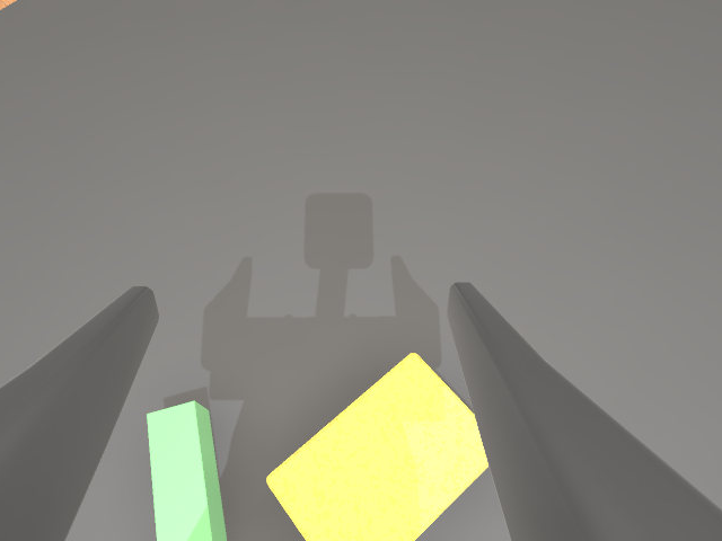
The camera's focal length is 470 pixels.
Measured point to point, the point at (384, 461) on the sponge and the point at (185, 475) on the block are 0.1 metres apart.
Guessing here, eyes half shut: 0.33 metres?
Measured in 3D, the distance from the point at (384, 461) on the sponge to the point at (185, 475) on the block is 0.1 metres.
